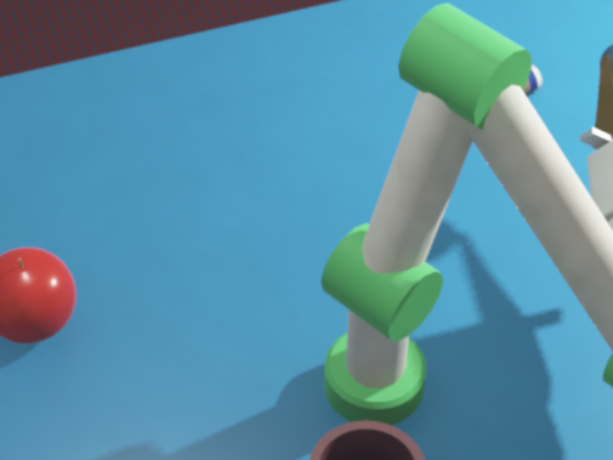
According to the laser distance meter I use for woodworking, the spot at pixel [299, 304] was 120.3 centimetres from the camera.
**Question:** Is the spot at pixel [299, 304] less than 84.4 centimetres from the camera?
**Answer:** No

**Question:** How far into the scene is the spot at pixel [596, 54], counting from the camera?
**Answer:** 139.3 centimetres

